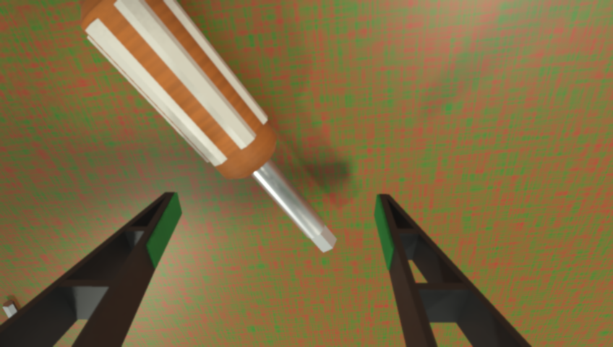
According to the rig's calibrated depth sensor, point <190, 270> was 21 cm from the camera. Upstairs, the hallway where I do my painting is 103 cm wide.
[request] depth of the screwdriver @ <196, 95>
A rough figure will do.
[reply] 12 cm
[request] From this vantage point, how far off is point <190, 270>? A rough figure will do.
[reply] 21 cm
